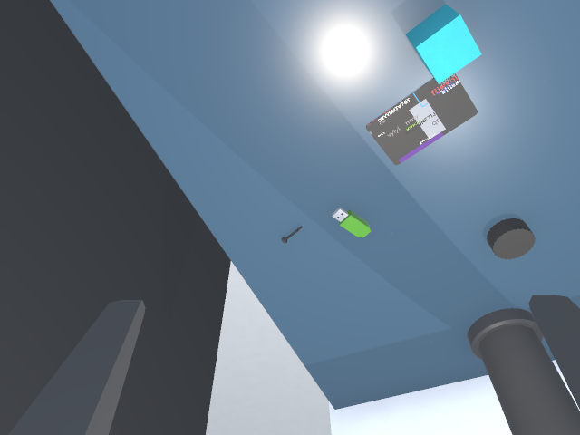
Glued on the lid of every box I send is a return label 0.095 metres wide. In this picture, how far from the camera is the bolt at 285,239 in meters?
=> 0.473 metres
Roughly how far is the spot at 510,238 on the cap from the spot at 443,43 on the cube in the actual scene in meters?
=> 0.236 metres
